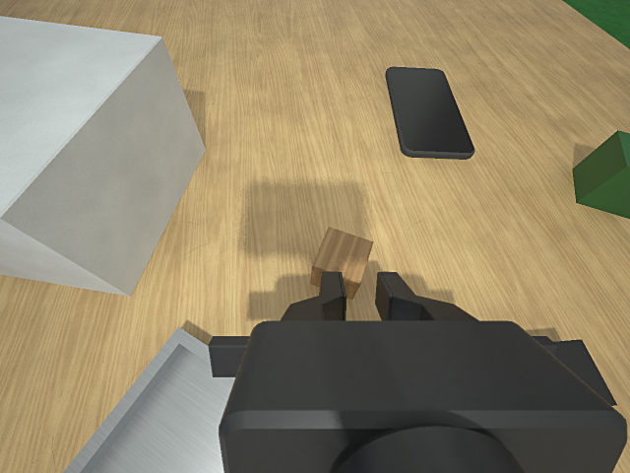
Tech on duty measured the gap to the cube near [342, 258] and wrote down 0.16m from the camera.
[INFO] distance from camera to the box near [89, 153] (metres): 0.129
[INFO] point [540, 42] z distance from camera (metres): 0.367
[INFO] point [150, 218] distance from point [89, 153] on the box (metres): 0.058
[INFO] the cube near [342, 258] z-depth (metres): 0.16
